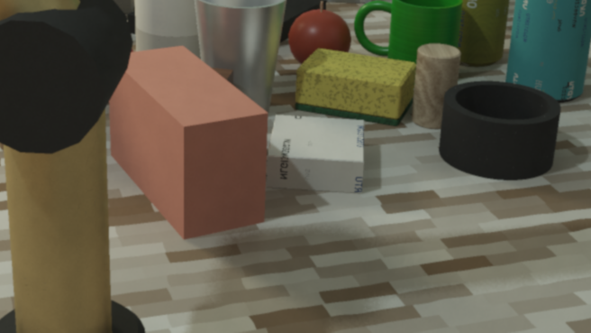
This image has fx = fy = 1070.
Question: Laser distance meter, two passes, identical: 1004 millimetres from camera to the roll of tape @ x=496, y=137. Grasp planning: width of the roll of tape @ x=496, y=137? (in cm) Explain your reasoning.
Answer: Depth = 100.4 cm (your figure)
Edge pixels: (441, 123), (556, 137)
Size in pixels = sqrt((556 - 441)**2 + (137 - 123)**2) = 116 px
Real size = depth * size in pixels / focal length = 100.4 * 116 / 1070 = 10.9 cm
